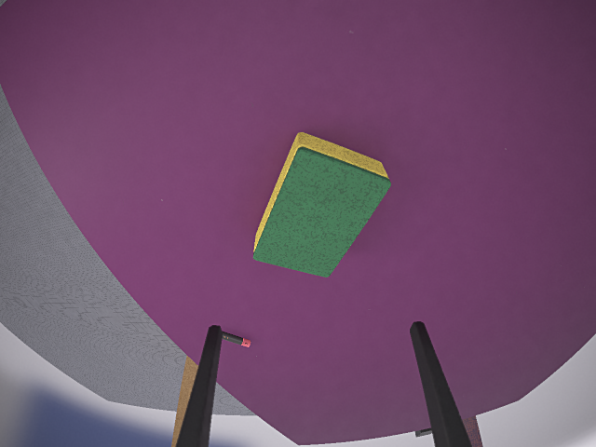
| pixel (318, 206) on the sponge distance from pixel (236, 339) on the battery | 10.2 inches. |
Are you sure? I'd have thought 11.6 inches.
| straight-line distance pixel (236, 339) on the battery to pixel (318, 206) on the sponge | 10.2 inches. |
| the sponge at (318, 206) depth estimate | 8.3 inches. |
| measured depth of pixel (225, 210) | 9.9 inches. |
